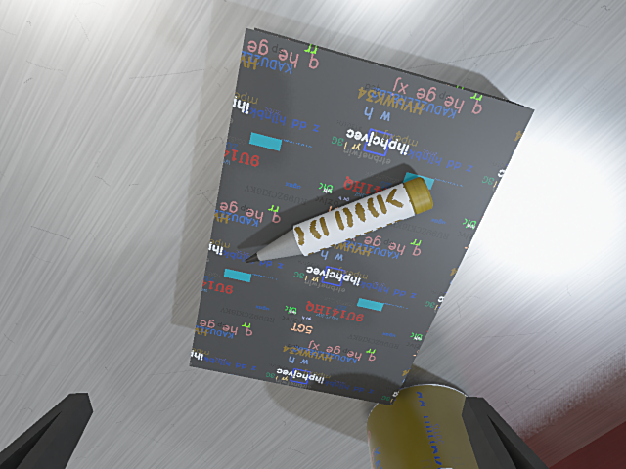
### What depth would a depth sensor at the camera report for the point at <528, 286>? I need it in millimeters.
roughly 234 mm

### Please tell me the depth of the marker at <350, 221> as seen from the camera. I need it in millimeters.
roughly 174 mm

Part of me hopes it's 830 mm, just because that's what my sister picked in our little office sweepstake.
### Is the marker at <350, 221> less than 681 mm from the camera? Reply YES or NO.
YES

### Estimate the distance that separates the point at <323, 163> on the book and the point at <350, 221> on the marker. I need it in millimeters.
roughly 27 mm

